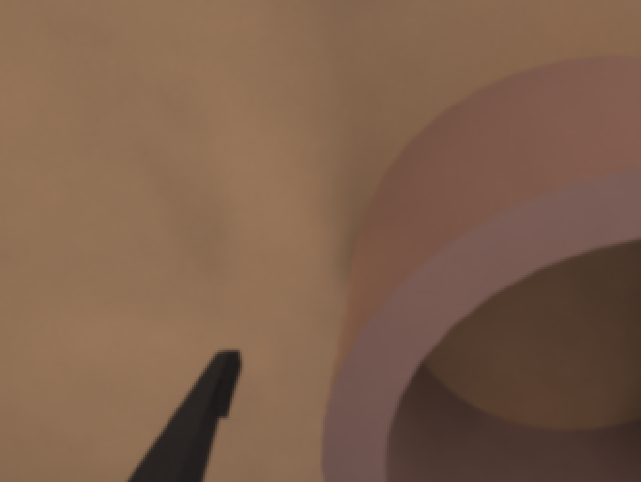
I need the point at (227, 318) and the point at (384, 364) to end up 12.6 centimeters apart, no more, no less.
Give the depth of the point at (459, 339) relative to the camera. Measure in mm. 145 millimetres.
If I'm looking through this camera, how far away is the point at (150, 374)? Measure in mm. 160 millimetres.
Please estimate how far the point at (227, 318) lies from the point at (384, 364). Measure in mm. 66 millimetres.
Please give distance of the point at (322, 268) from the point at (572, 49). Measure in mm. 64 millimetres.
